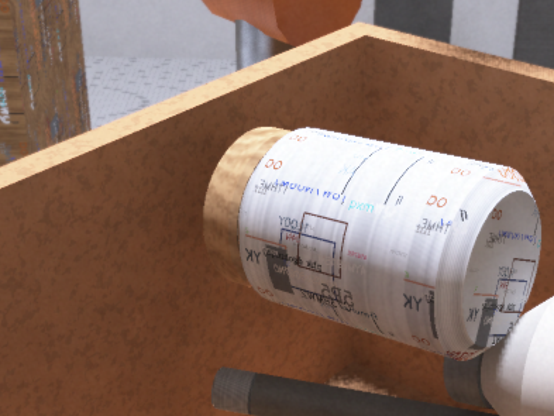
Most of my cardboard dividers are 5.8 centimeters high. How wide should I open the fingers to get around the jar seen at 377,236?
~5.8 centimeters
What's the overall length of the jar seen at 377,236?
~11 centimeters
